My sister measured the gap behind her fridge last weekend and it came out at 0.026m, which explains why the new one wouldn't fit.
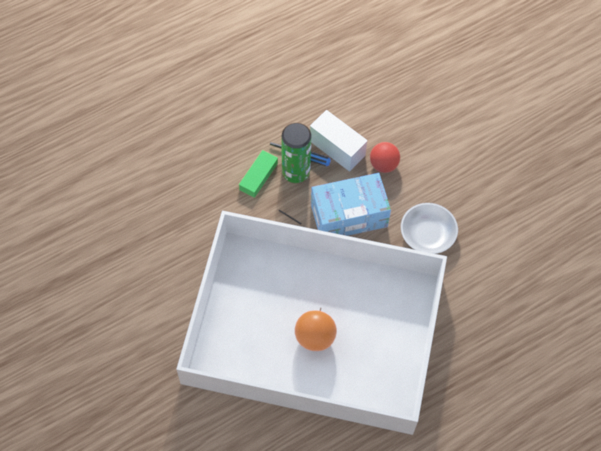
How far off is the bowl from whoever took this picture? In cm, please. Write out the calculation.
Real size ≈ 10.2 cm
Edges: (401, 221), (457, 233)
Size in the image = √((457 − 401)² + (233 − 221)²) = 57 px
Focal length ≈ 1070 px
Depth = focal length × real size ÷ size in the image = 1070 × 10.2 ÷ 57 = 191.5 cm
